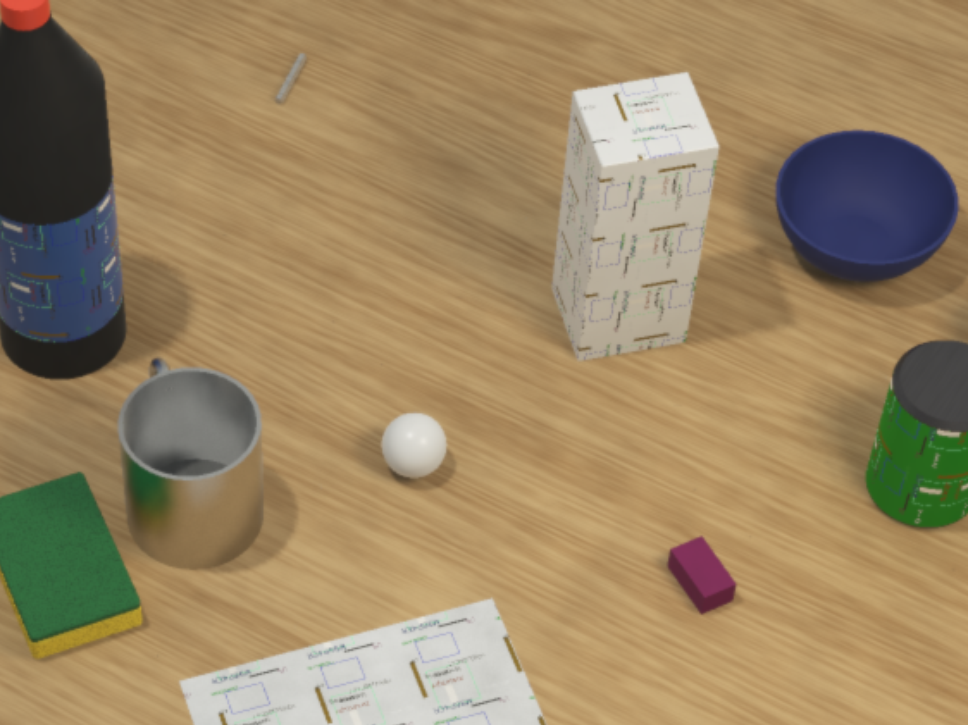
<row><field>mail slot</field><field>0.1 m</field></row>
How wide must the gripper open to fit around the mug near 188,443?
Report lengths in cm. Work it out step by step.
Distance ≈ 171.2 cm
Endpoints: (122, 465), (260, 461)
Size in pixels = √((260 - 122)² + (465 - 461)²) = 138 px
Focal length ≈ 2730 px
Physical size = distance × size in pixels / focal length = 171.2 × 138 / 2730 = 8.7 cm
